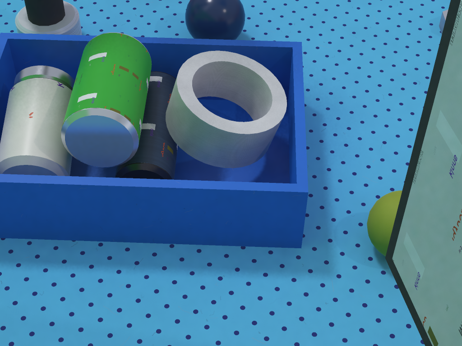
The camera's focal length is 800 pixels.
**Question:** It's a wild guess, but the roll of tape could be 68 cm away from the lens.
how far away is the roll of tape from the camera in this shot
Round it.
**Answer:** 69 cm

